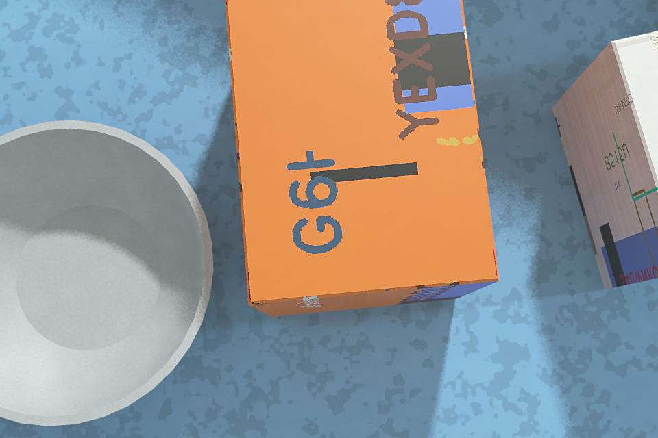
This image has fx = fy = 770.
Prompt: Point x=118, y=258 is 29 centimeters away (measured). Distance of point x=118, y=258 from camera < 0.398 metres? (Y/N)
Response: Y.

